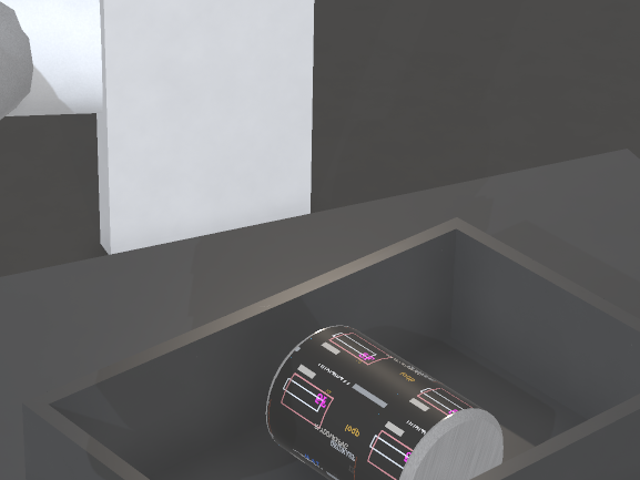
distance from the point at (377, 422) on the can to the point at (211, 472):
0.12 metres
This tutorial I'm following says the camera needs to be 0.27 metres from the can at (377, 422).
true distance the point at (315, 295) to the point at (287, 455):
0.09 metres
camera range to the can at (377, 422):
1.3 metres
